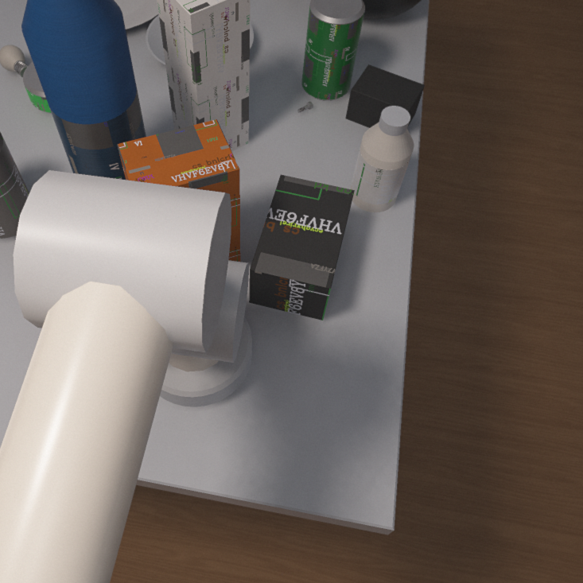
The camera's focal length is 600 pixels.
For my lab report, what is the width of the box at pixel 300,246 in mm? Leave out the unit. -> 81
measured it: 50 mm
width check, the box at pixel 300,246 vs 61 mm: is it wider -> Nope.
